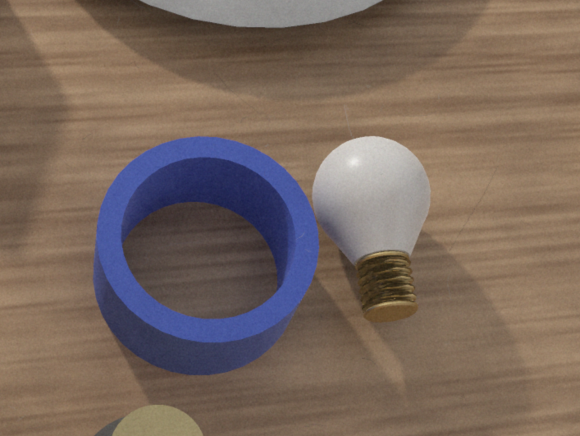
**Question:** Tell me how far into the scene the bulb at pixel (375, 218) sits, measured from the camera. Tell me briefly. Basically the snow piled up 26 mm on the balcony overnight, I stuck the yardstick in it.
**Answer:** The depth of the bulb at pixel (375, 218) is 542 mm.

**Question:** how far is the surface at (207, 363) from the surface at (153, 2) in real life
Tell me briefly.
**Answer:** From the surface at (153, 2) to the surface at (207, 363) it is 186 mm.

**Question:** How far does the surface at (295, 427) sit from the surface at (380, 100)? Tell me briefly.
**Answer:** Measured in 3D, the distance from the surface at (380, 100) to the surface at (295, 427) is 179 mm.

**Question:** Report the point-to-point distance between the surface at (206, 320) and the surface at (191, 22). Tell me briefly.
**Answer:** The 3D distance between the surface at (206, 320) and the surface at (191, 22) comes to 184 mm.

